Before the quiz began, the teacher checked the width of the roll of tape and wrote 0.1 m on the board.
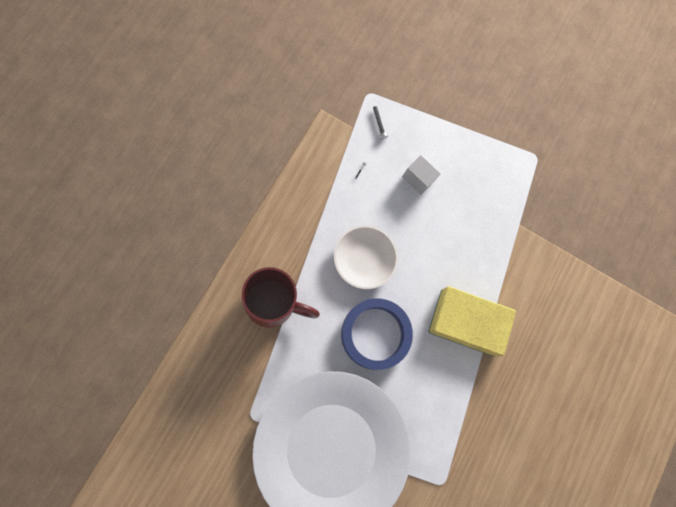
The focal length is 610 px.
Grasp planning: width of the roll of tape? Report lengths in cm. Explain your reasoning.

True span = 10.0 cm (your figure)
So the width is 10.0 cm.
